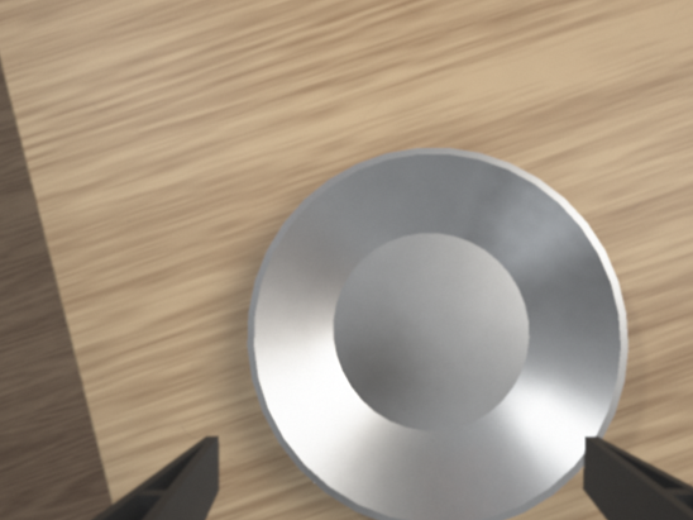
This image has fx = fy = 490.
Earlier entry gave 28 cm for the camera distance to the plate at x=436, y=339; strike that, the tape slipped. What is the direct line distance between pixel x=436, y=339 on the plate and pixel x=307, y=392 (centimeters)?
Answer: 6
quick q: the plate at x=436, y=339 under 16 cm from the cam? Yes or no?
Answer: no
